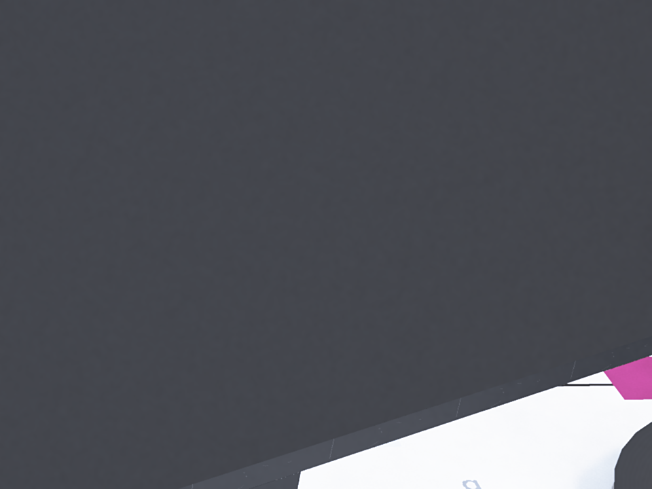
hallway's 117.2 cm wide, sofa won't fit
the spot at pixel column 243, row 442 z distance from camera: 77 cm
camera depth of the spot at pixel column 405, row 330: 80.4 cm
